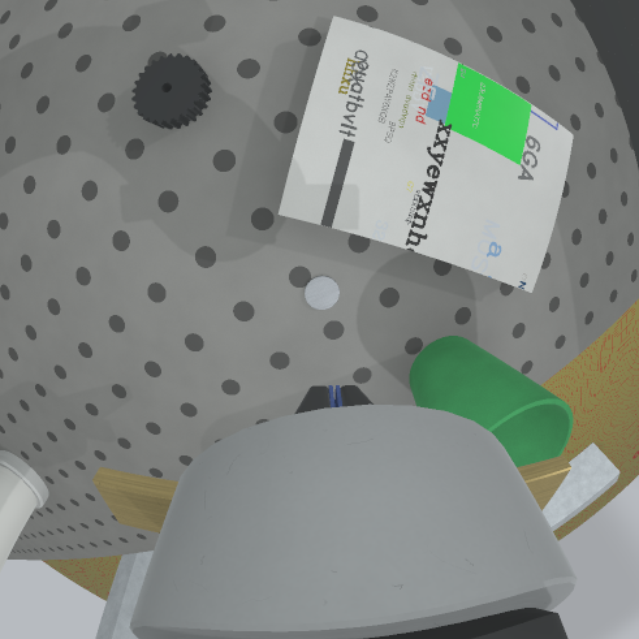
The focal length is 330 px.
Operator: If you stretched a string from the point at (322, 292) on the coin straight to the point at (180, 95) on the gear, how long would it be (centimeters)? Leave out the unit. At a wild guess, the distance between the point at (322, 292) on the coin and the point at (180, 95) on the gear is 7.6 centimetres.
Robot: 14.5
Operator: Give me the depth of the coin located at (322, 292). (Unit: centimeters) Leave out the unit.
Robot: 20.3
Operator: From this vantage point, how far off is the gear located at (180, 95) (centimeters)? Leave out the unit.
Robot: 13.6
